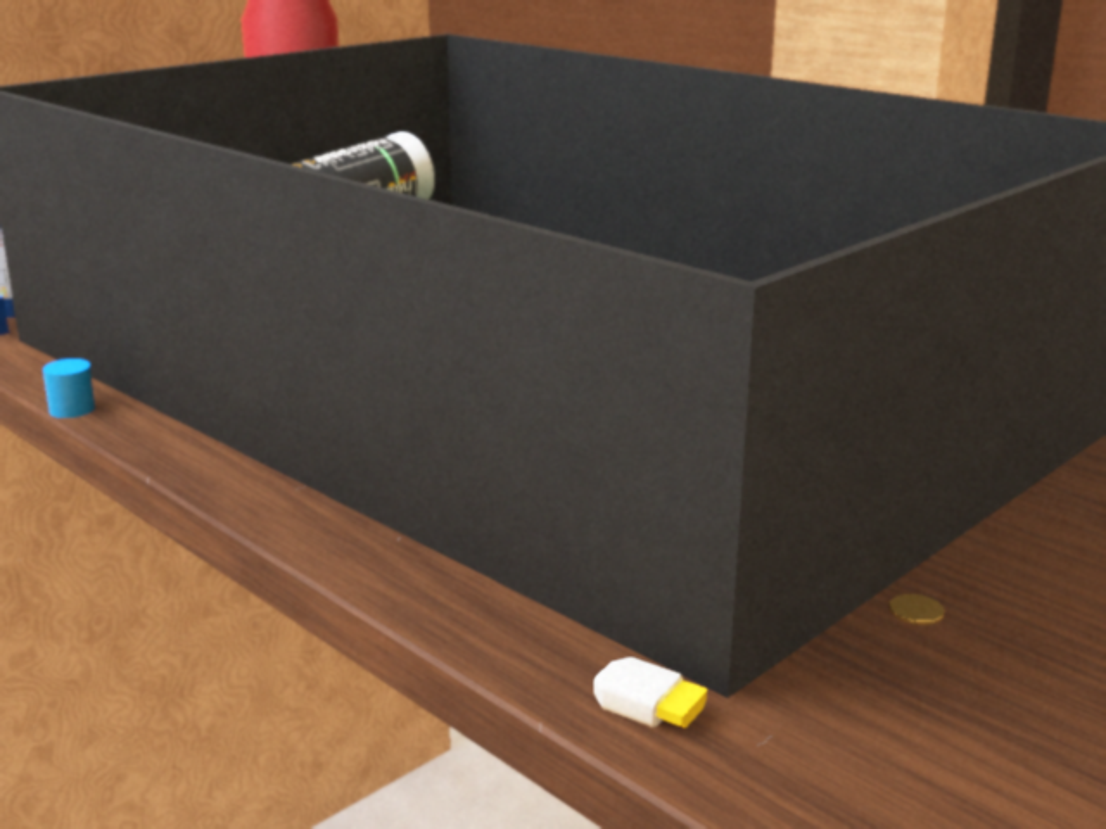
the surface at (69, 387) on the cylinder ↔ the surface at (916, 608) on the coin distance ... 49.3 cm.
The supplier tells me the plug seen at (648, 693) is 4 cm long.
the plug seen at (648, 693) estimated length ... 4 cm.
